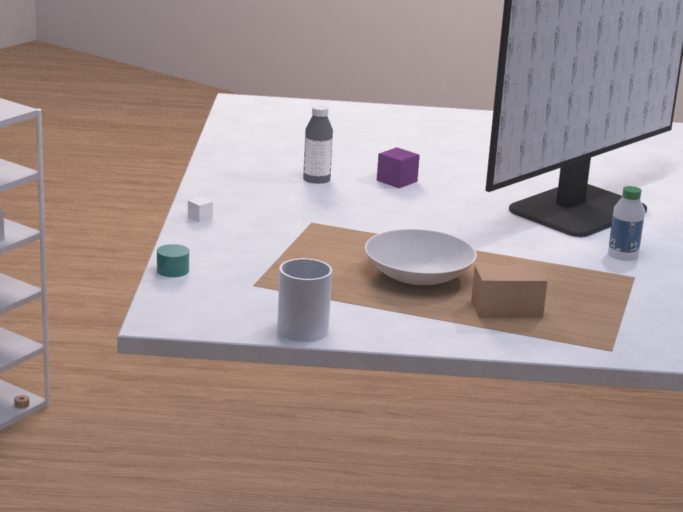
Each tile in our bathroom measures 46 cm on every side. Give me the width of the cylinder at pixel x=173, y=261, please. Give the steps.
Distance ≈ 220.5 cm
Opposite edges: (157, 260), (189, 260)
Apparent size = 189 − 157 = 32 px
Focal length ≈ 1430 px
Actual size = distance × apparent size / focal length = 220.5 × 32 / 1430 = 4.9 cm
